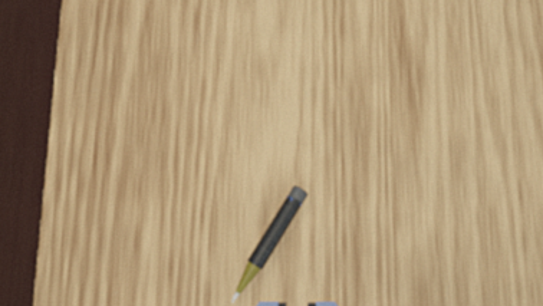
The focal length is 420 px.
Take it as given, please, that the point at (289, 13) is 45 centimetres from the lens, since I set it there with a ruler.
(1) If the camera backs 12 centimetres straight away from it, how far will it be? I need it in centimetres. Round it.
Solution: 57 centimetres
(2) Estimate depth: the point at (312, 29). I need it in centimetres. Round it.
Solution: 45 centimetres
